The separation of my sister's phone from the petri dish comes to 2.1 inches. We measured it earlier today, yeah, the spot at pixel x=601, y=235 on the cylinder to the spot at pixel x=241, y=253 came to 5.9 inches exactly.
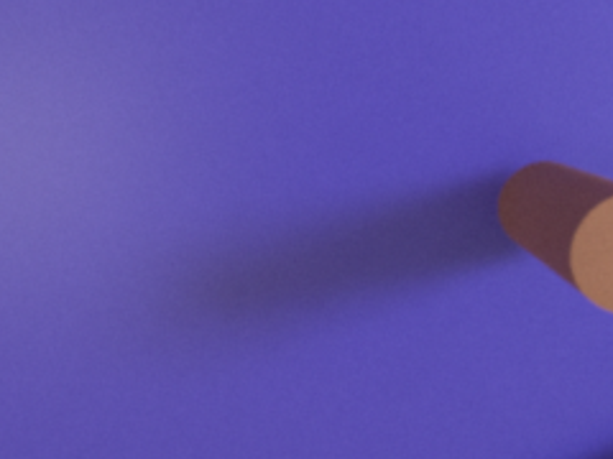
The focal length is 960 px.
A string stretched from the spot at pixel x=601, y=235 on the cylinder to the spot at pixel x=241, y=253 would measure 5.9 inches.
